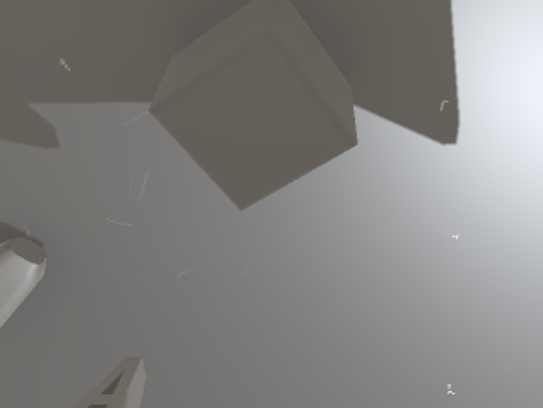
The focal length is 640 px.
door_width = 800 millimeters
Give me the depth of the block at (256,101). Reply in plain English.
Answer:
Around 119 millimeters.
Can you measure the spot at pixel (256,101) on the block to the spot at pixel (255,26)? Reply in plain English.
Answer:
Close to 14 millimeters.
